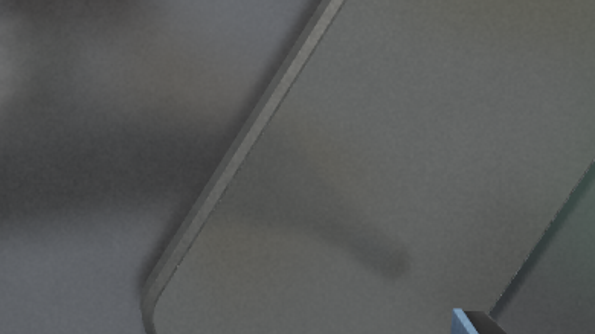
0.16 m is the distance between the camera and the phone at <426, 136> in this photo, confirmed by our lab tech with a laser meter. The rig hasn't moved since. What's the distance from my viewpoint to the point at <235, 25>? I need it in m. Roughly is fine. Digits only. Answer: 0.15
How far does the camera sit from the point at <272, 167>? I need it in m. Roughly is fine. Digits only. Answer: 0.15
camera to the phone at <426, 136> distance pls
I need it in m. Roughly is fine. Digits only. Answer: 0.16
